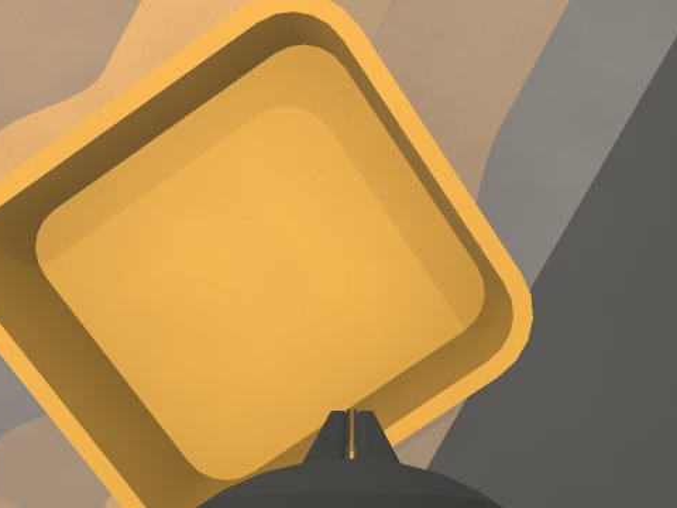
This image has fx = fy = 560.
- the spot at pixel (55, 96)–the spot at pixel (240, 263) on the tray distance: 8 cm
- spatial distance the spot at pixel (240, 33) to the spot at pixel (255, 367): 11 cm
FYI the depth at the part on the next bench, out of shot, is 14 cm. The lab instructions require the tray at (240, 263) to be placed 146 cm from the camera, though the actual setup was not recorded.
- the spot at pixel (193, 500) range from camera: 18 cm
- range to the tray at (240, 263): 19 cm
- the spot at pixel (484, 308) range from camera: 19 cm
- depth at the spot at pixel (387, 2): 18 cm
